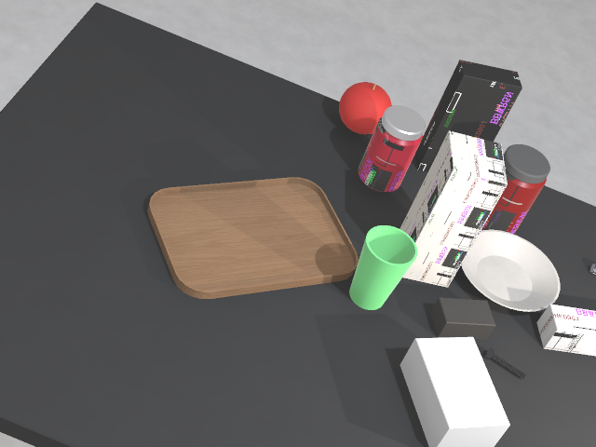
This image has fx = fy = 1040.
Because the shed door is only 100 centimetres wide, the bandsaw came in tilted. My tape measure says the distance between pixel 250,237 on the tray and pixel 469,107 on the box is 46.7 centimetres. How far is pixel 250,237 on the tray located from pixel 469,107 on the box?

46.7 centimetres

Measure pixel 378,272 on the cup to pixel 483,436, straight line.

28.9 centimetres

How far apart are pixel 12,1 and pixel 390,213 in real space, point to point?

222.4 centimetres

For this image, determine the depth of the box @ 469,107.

184 centimetres

